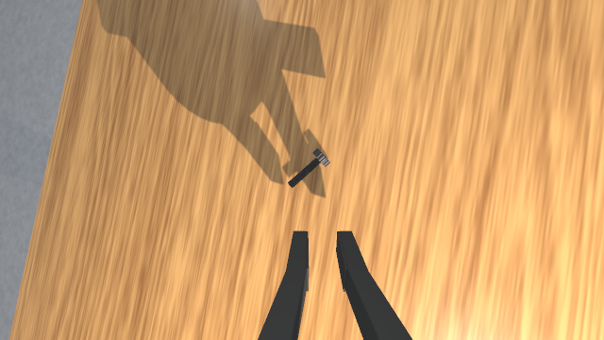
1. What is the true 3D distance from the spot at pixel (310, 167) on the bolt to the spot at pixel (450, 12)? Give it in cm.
14.5 centimeters
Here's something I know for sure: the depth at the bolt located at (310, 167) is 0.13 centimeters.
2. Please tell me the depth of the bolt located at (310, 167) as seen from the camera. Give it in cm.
0.13 centimeters can't be right. It looks like about 16.4 centimeters.
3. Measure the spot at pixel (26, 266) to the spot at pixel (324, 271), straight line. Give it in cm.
34.2 centimeters
